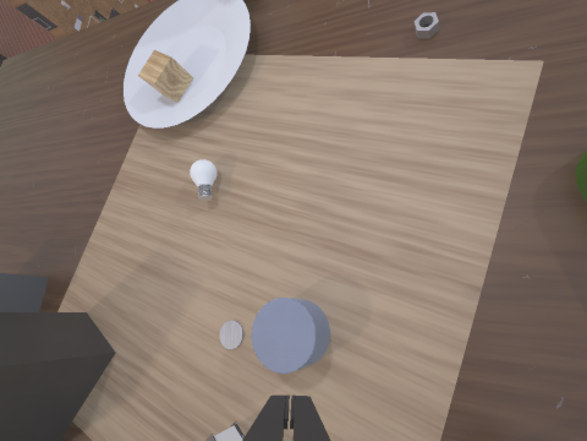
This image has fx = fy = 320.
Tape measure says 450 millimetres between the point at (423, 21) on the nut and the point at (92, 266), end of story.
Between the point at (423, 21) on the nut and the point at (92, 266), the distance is 450 millimetres.
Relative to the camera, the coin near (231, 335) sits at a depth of 294 millimetres.
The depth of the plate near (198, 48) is 418 millimetres.
